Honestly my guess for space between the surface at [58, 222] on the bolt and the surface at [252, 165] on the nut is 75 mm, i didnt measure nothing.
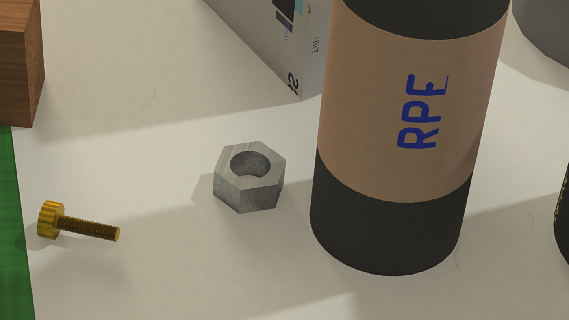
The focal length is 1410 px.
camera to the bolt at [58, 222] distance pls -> Roughly 533 mm
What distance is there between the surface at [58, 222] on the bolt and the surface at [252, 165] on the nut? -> Roughly 83 mm
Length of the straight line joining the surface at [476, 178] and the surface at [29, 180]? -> Roughly 182 mm
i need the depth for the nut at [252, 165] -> Roughly 567 mm
